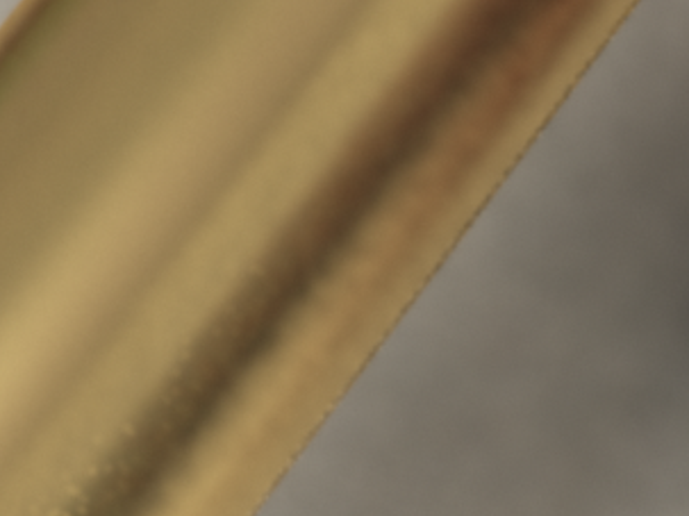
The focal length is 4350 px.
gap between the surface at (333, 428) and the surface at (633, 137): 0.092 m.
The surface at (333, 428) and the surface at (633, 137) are 0.092 m apart.
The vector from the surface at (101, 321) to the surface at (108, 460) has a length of 0.017 m.
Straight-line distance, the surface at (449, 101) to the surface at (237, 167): 0.031 m.
